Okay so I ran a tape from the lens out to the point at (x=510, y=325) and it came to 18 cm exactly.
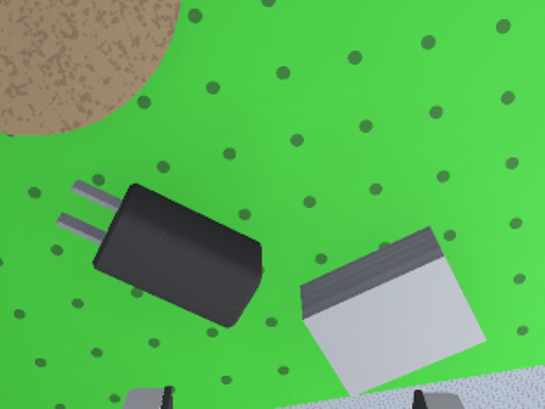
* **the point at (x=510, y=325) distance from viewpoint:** 18 cm
